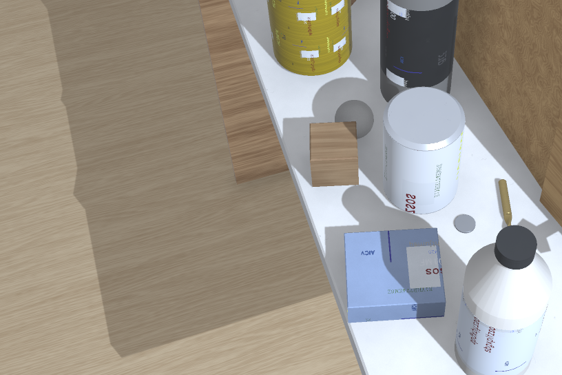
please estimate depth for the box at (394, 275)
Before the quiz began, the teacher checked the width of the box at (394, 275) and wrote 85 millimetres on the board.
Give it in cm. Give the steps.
True span ≈ 8.5 cm (as stated)
Edge pixels: (346, 277), (441, 272)
Span in pixels = √((441 − 346)² + (277 − 272)²) = 95 px
Focal length ≈ 940 px
Depth = focal length × true span ÷ span in pixels = 940 × 8.5 ÷ 95 = 84.1 cm
